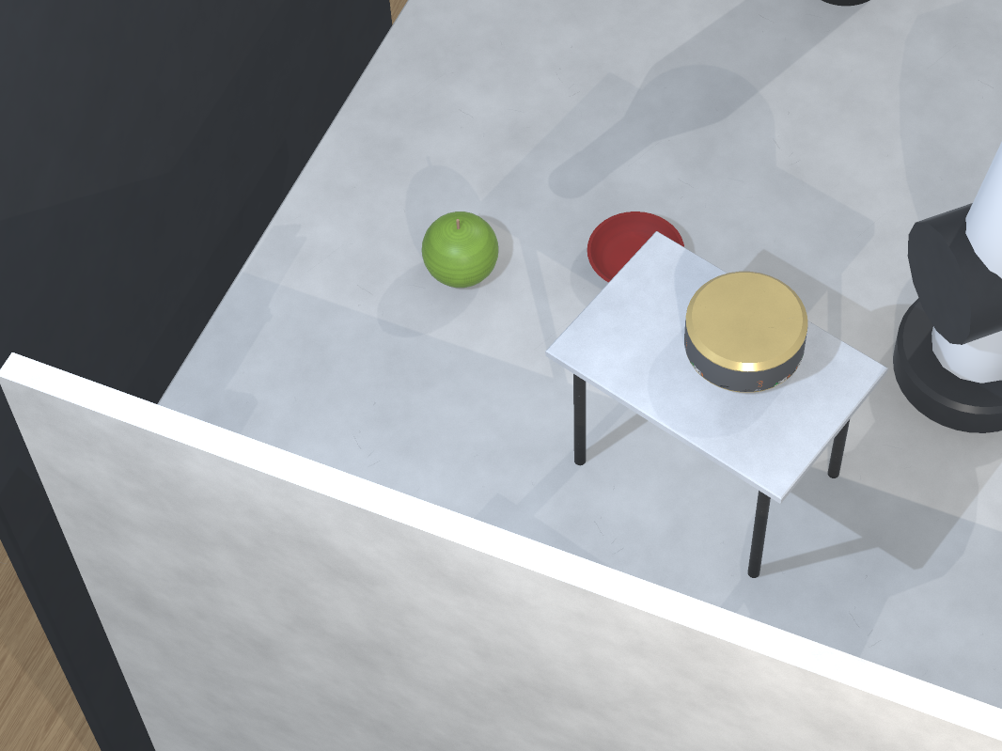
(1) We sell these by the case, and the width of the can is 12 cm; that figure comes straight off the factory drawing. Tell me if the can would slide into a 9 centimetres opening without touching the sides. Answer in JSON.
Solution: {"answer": false}
